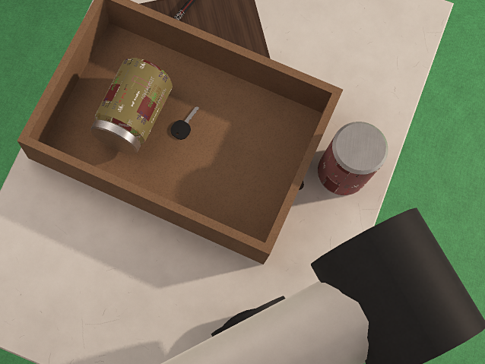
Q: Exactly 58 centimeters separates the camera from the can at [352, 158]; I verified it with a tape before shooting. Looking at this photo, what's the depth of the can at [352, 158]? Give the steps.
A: Depth = 58.0 cm (from the question)
Answer: 58.0 cm
